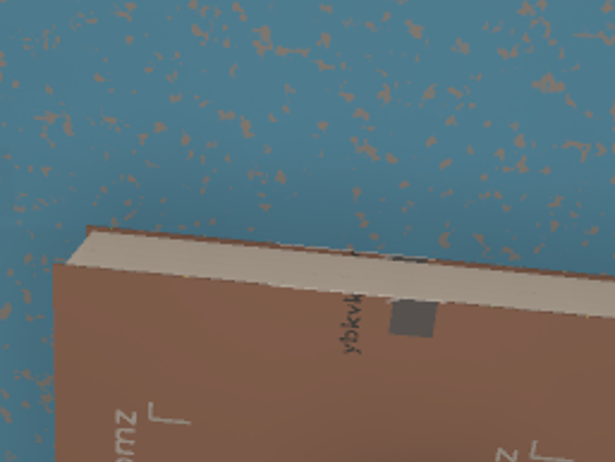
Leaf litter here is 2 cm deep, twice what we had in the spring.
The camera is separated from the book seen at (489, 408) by 24.6 cm.
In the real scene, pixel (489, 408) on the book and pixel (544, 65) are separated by 9.6 cm, point to point.
